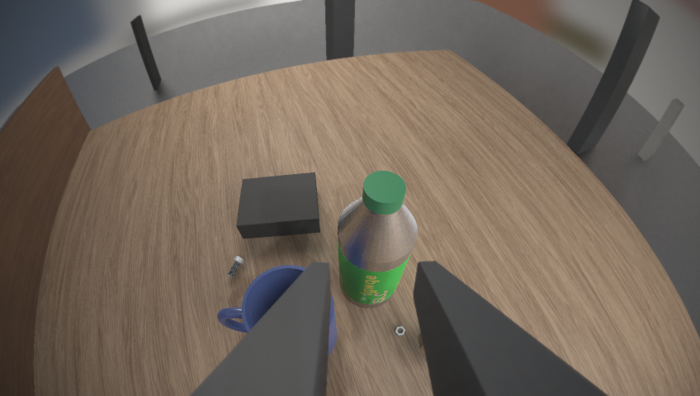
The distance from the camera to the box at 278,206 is 35.7 cm.
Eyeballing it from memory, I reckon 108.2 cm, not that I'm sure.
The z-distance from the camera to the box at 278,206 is 35.7 cm.
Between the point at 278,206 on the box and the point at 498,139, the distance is 42.7 cm.
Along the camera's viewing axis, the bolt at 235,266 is 32.6 cm out.
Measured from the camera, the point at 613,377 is 21.9 cm away.
